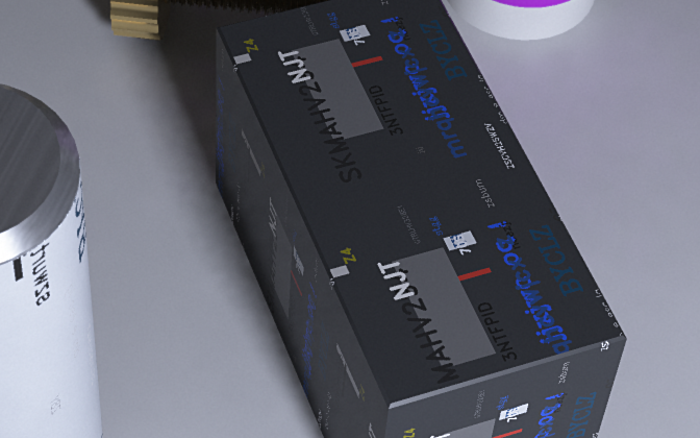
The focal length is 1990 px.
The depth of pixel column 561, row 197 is 59.9 centimetres.
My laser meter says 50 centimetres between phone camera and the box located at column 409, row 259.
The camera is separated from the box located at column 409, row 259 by 50 centimetres.
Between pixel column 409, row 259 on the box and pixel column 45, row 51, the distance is 18.2 centimetres.
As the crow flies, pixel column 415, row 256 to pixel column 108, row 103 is 15.5 centimetres.
